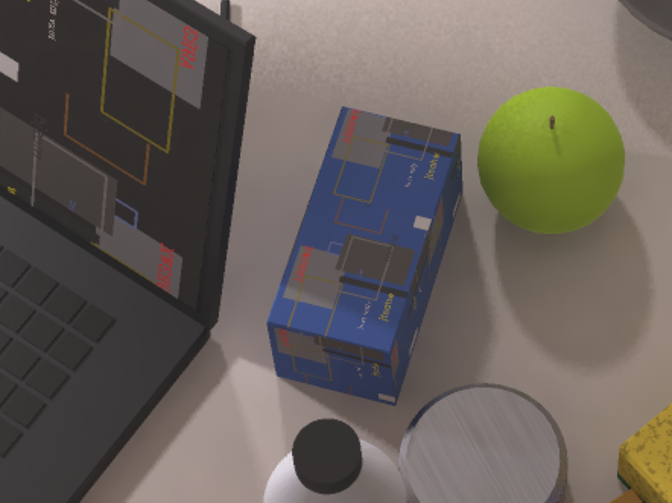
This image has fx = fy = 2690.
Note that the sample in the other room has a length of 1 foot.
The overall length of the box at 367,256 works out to 0.5 feet.
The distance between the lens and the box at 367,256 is 4.5 feet.
